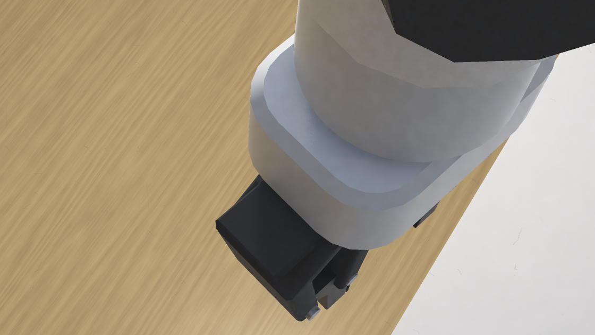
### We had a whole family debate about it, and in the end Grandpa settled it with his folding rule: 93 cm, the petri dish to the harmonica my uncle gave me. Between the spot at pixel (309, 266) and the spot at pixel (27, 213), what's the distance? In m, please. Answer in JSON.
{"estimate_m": 1.101}

